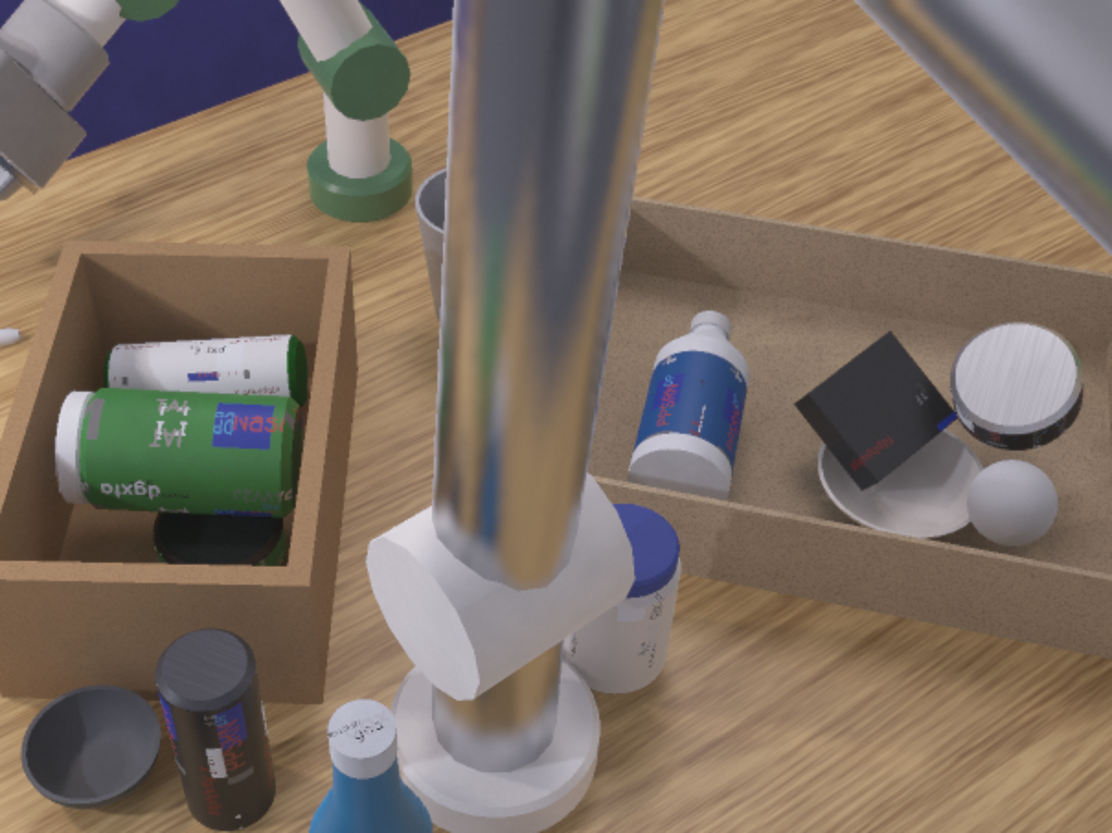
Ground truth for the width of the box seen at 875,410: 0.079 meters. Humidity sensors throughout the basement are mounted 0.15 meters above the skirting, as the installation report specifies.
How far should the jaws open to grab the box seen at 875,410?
0.079 meters.
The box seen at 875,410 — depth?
0.959 meters.
